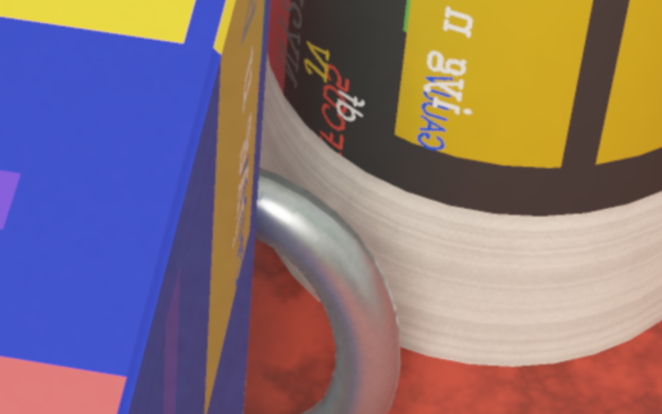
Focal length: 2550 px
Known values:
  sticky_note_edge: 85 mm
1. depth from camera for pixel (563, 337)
approx. 457 mm
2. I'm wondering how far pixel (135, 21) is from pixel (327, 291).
approx. 128 mm
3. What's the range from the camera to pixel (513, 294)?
approx. 446 mm
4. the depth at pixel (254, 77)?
approx. 287 mm
